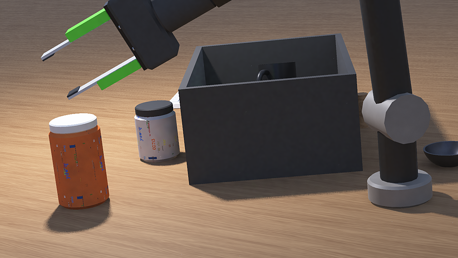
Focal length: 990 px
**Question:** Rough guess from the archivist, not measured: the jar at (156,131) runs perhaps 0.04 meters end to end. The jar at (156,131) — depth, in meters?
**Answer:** 1.84

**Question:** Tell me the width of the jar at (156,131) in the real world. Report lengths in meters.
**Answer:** 0.08

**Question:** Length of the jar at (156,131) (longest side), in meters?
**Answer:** 0.12

